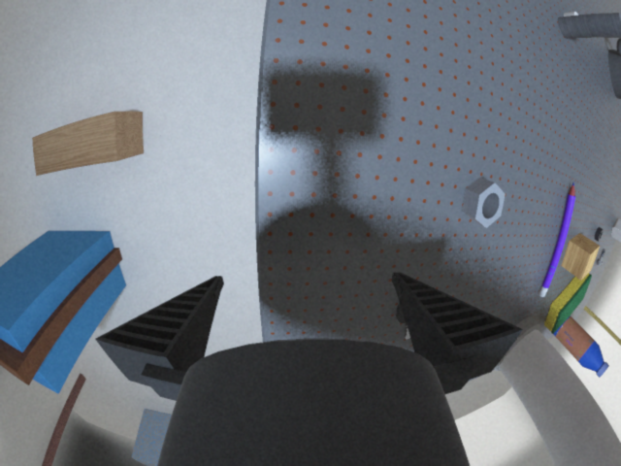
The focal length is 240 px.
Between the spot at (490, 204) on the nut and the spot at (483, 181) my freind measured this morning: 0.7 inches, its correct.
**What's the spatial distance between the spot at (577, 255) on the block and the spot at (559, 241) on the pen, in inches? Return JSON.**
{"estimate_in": 2.1}

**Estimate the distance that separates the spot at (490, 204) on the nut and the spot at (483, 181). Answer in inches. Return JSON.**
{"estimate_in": 0.7}

